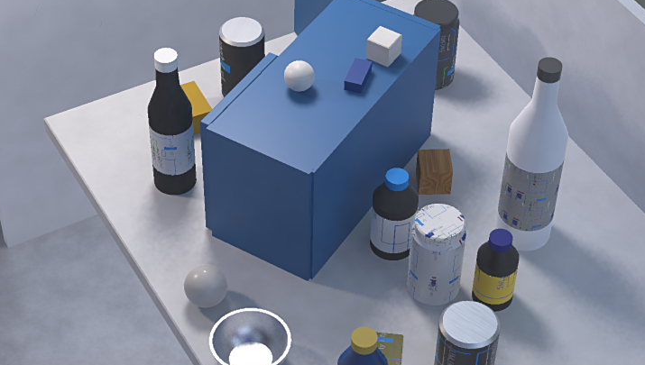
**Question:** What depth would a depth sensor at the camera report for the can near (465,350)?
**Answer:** roughly 1.74 metres

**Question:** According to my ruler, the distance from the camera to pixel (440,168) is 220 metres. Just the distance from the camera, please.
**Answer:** About 2.04 metres, going by the photo. Is 220 metres a typo?

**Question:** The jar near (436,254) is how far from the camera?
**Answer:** roughly 1.85 metres

